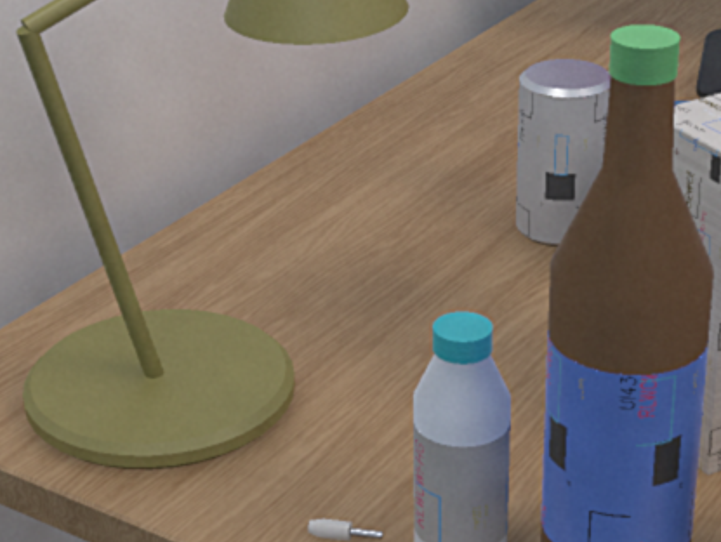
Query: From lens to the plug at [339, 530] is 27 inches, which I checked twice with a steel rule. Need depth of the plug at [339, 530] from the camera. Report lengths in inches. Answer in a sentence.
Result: The range from the camera to the plug at [339, 530] is 27 inches.
